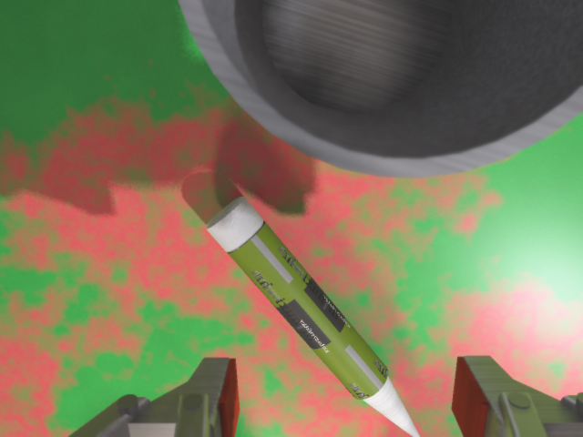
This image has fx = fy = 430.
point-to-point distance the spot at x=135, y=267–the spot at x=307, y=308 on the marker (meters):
0.076
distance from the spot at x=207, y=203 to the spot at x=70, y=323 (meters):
0.086
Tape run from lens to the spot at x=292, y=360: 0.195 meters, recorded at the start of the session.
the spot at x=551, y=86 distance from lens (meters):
0.07
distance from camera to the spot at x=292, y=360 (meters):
0.195
